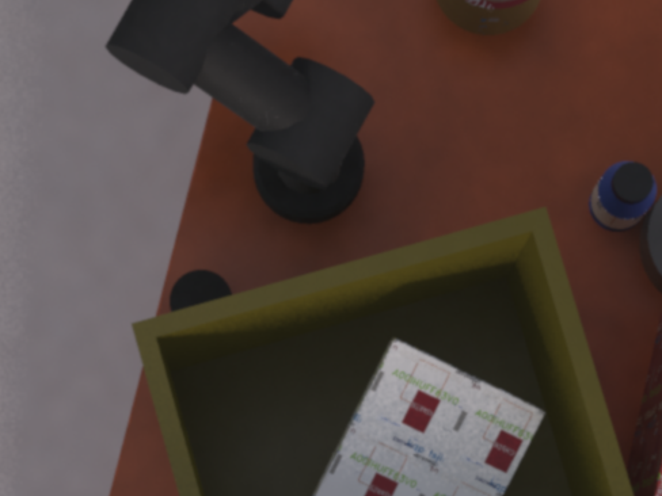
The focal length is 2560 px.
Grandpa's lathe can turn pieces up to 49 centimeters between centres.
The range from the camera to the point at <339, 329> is 200 centimeters.
